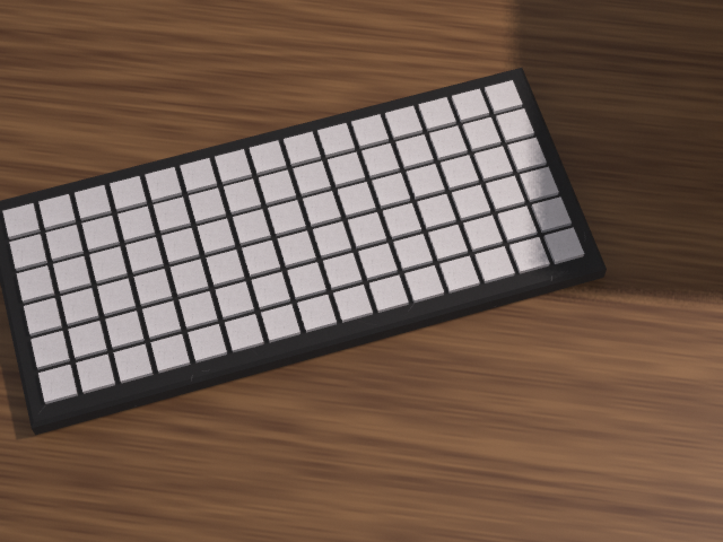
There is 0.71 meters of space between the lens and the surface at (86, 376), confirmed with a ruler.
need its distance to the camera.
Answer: 0.71 meters.
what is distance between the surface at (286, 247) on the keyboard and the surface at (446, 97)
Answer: 0.125 meters.
